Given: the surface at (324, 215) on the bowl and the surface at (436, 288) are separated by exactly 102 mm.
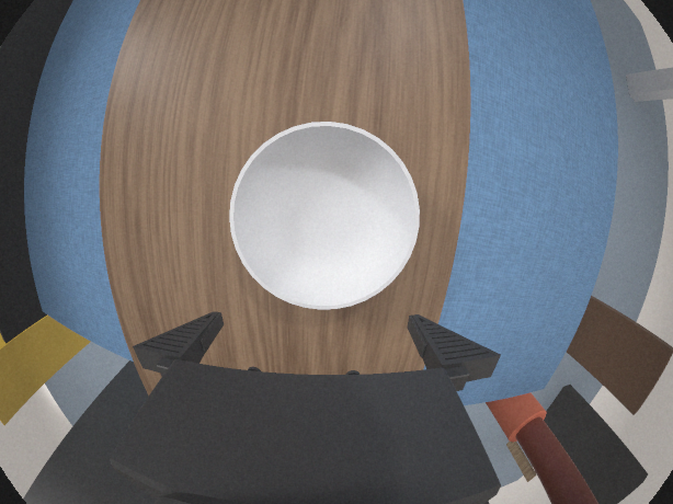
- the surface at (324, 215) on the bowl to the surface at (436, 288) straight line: 102 mm
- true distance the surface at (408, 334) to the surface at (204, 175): 199 mm
